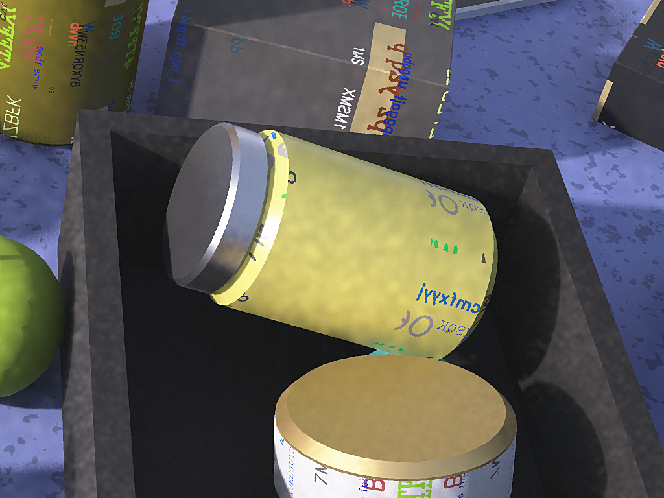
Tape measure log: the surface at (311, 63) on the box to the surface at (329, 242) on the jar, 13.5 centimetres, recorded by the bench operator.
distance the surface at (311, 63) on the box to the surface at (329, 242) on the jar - 13.5 centimetres
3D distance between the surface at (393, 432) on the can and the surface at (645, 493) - 7 centimetres
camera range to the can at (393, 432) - 44.5 centimetres
